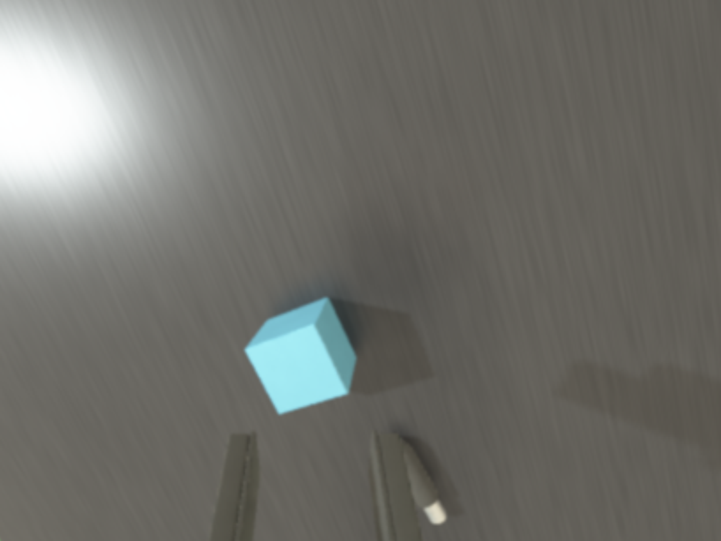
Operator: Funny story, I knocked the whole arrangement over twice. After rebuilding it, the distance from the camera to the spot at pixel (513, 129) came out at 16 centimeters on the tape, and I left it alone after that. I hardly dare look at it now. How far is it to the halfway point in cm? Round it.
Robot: 8 centimeters
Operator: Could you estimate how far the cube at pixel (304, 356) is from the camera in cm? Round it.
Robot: 16 centimeters
